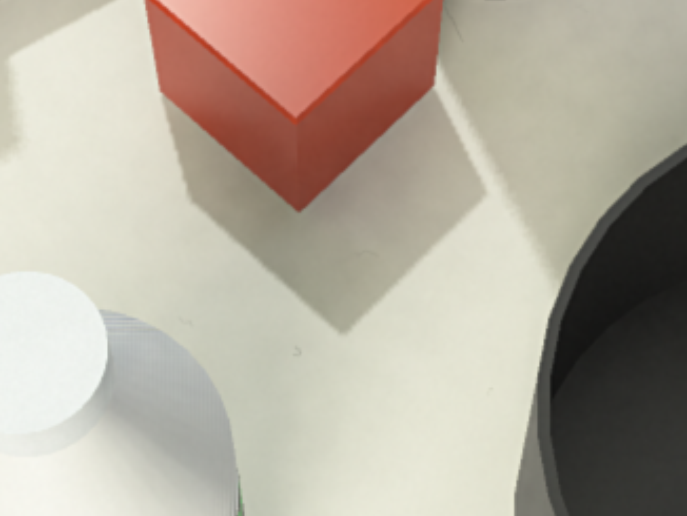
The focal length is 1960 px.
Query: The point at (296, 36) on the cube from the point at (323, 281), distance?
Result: about 7.7 centimetres
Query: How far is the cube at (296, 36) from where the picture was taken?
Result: about 54 centimetres
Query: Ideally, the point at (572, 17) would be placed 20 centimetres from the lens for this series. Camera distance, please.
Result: about 61.2 centimetres
